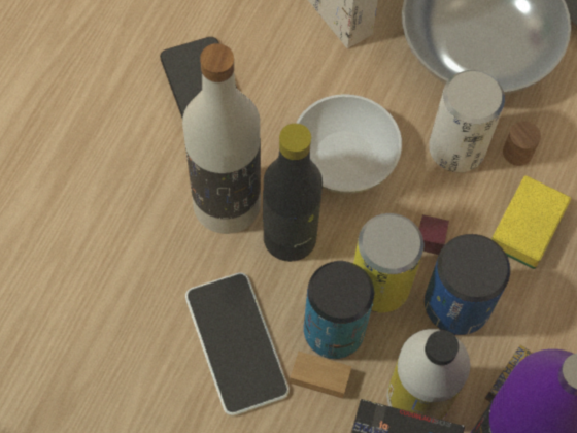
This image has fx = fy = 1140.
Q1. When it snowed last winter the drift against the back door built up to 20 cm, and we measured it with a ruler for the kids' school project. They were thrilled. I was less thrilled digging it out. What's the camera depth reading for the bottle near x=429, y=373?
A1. It's roughly 106.4 cm from the lens.

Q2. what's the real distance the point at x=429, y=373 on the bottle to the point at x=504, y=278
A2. About 14.1 cm, straight-line.

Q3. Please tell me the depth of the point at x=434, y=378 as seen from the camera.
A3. Its depth is about 106.5 cm.

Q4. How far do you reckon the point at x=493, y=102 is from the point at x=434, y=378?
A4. It comes to 31.8 cm.

